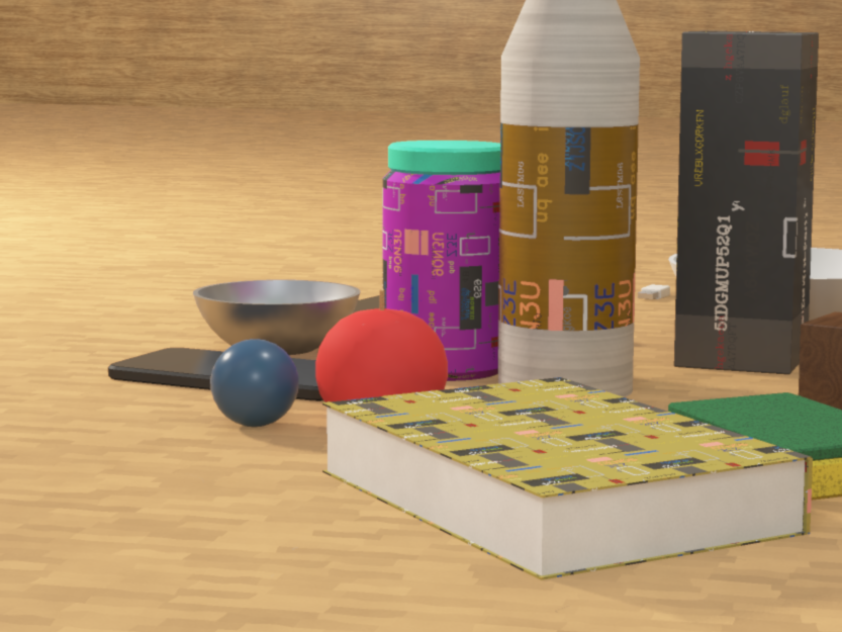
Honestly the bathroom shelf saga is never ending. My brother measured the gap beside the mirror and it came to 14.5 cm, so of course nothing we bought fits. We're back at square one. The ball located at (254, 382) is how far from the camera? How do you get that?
Actual span ≈ 4.4 cm
Edge pixels: (210, 383), (298, 383)
Apparent span = 298 - 210 = 88 px
Focal length ≈ 1900 px
Depth = focal length · actual span / apparent span = 1900 · 4.4 / 88 = 95.0 cm
